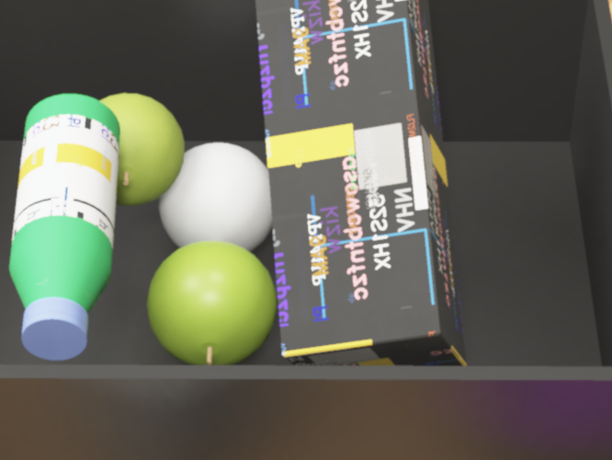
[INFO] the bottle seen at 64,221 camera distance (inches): 36.3
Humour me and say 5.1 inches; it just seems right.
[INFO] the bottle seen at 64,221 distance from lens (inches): 36.3
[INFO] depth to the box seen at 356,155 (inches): 35.7
